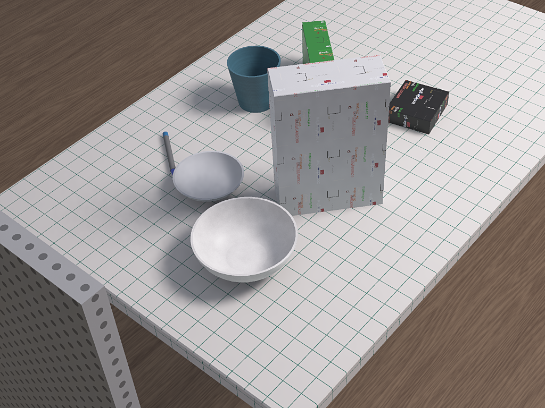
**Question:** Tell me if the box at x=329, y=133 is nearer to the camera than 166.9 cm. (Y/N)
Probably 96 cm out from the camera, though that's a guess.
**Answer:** Y

